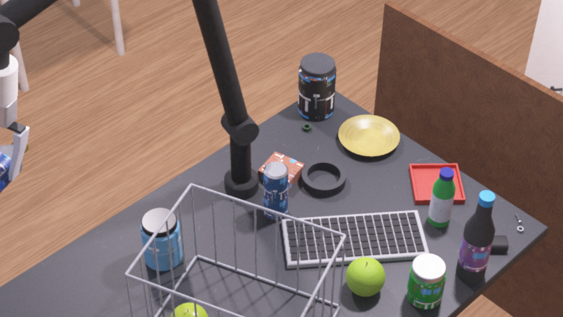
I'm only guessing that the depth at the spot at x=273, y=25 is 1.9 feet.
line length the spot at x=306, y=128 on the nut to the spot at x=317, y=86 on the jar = 0.4 feet
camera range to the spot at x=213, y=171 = 7.2 feet
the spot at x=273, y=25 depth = 12.2 feet
